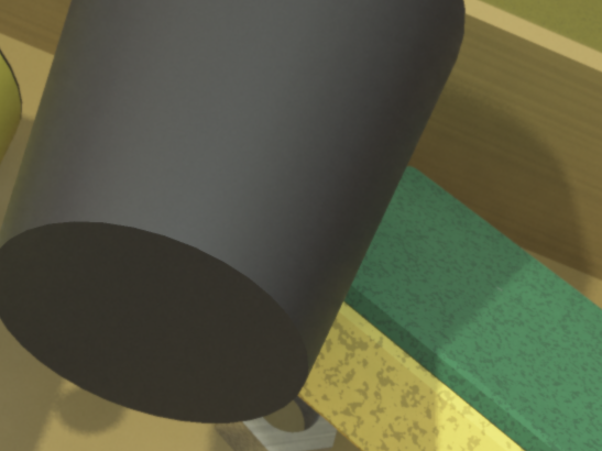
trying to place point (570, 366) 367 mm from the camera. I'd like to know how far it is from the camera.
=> 274 mm
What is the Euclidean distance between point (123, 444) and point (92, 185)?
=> 111 mm
